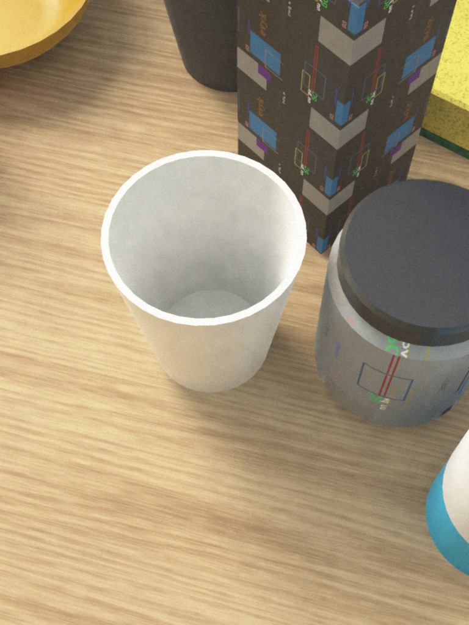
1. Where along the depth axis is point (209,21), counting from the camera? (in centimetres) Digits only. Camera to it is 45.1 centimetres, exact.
45.1
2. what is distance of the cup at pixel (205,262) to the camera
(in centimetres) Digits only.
42.9
